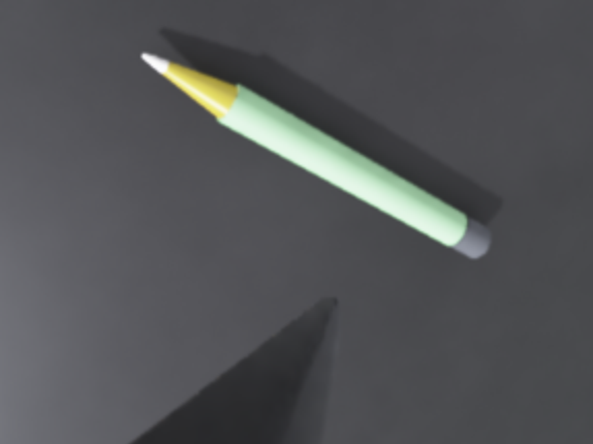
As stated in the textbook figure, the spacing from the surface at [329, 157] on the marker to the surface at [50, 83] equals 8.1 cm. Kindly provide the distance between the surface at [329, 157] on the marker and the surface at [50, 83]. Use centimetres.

8.1 cm

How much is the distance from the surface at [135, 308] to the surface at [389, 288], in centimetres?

About 8.5 cm

